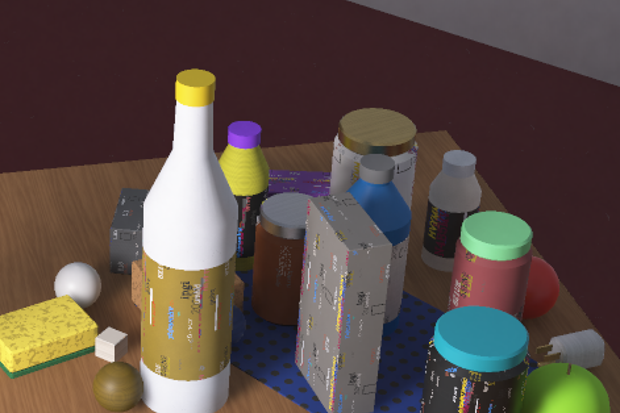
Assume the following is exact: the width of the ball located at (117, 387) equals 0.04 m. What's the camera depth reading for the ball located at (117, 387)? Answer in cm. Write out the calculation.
Physical span = 4.0 cm (from the question)
Edge pixels: (94, 387), (142, 387)
Span in the image = 142 - 94 = 48 px
Focal length ≈ 1730 px
Depth = focal length · physical span / span in the image = 1730 · 4.0 / 48 = 144.2 cm
